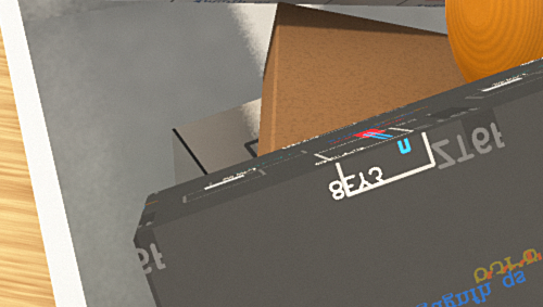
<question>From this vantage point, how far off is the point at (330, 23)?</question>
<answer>349 millimeters</answer>
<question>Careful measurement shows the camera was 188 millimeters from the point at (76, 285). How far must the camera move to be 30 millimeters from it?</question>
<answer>158 millimeters</answer>
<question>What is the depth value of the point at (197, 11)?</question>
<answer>449 millimeters</answer>
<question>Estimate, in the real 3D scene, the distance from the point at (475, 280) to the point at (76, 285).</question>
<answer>71 millimeters</answer>
